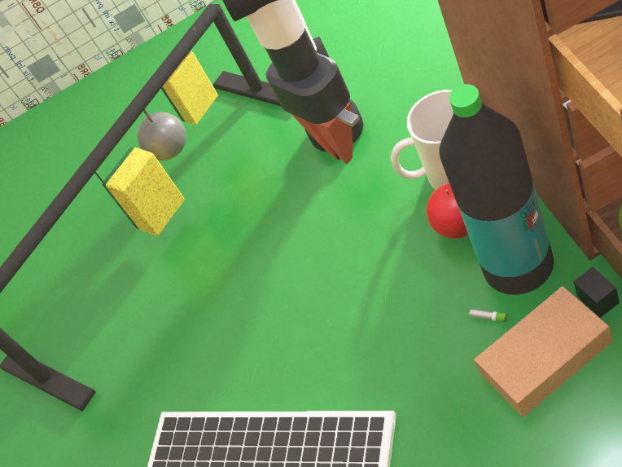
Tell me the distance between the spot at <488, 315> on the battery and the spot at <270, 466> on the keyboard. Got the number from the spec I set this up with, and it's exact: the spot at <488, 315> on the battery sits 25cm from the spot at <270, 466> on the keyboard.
25cm
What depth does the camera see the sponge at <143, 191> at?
approx. 113.9cm
